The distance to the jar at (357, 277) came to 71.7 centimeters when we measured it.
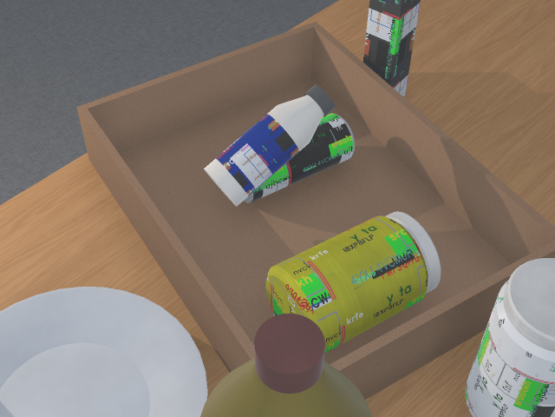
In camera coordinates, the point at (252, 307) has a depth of 80.4 centimeters.
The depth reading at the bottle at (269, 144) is 81.1 centimeters.
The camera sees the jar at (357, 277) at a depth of 71.7 centimeters.
